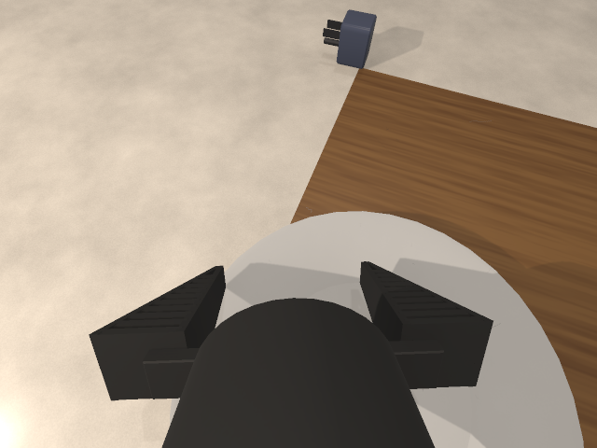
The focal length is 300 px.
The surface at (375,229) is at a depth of 7.2 inches.
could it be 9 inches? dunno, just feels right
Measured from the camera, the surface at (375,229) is 7.2 inches away.
